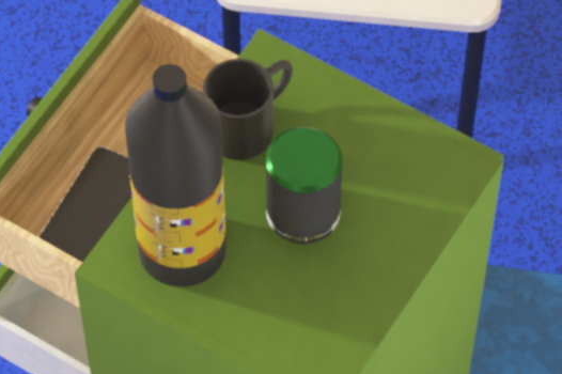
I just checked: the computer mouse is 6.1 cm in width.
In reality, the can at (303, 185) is 7 cm wide.
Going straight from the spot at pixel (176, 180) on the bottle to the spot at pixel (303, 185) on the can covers 16 cm.
